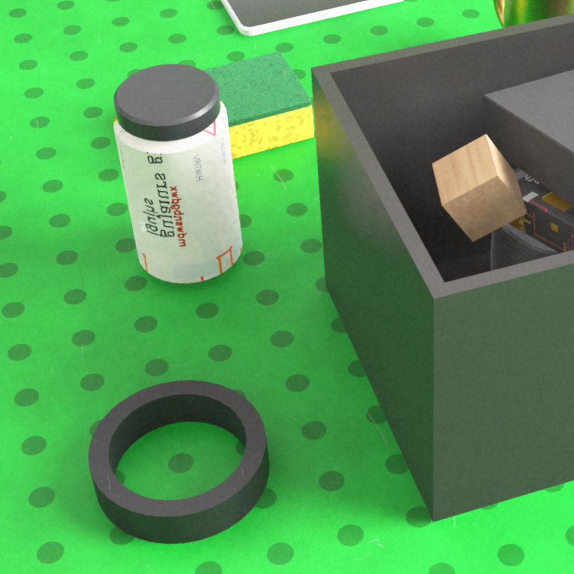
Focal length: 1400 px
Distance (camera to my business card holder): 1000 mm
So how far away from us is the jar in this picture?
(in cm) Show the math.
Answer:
True size ~ 6.6 cm
Endpoints: (123, 180), (232, 167)
Size in pixels = sqrt((232 - 123)**2 + (180 - 167)**2) = 110 px
Distance from the camera = focal length * true size / size in pixels = 1400 * 6.6 / 110 = 84.0 cm
